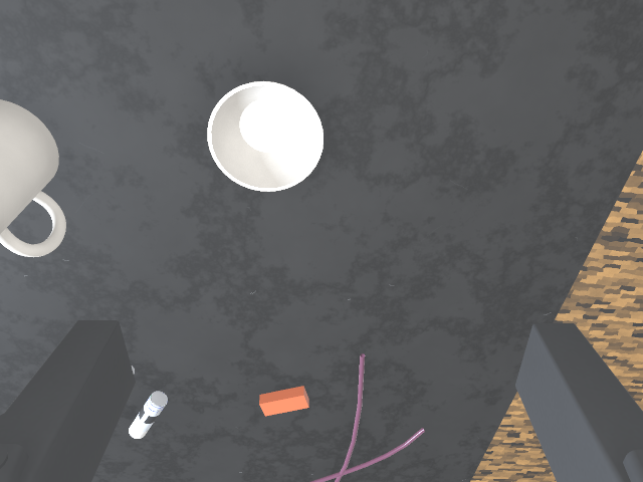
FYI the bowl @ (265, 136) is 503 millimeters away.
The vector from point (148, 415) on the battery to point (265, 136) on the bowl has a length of 453 millimeters.
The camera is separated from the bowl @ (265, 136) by 503 millimeters.
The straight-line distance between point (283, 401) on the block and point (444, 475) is 363 millimeters.
